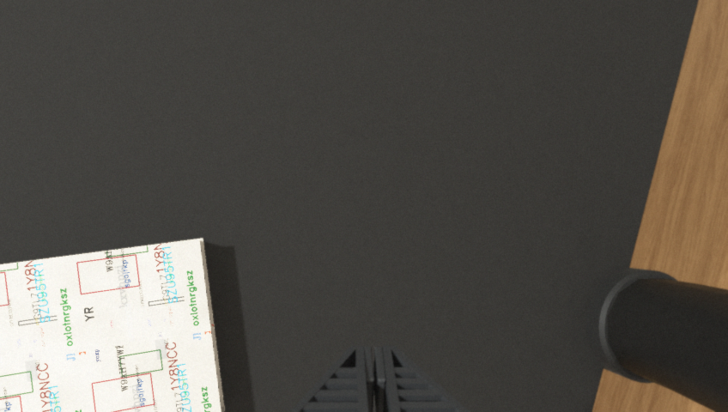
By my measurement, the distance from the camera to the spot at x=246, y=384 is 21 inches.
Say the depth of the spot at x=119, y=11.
Relative to the camera, the spot at x=119, y=11 sits at a depth of 20.6 inches.
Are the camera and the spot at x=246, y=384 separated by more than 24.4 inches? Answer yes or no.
No
